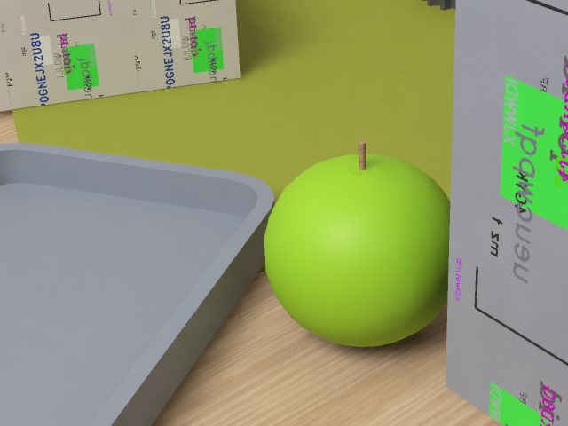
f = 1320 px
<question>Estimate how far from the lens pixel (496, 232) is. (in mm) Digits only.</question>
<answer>400</answer>
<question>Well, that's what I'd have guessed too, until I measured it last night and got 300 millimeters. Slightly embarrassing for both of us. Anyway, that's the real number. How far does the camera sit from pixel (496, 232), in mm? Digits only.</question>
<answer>300</answer>
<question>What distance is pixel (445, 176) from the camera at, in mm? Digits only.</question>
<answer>431</answer>
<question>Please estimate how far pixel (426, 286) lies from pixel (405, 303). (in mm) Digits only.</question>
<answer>7</answer>
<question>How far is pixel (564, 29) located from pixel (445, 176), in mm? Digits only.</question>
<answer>171</answer>
